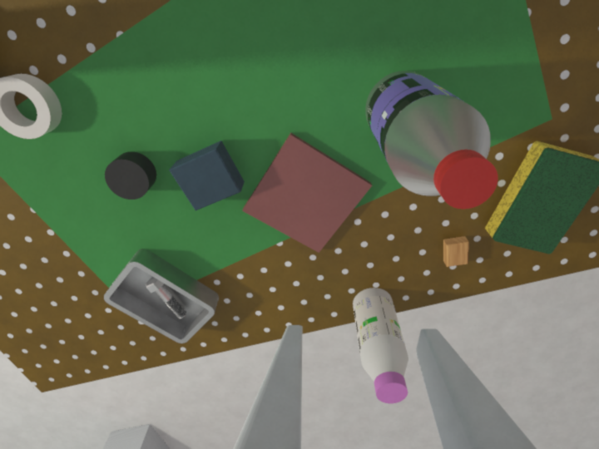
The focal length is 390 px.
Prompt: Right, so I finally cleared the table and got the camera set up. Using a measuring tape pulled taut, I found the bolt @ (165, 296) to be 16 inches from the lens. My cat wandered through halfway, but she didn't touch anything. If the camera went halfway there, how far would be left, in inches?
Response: 8

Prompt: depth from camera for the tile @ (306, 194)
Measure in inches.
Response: 14

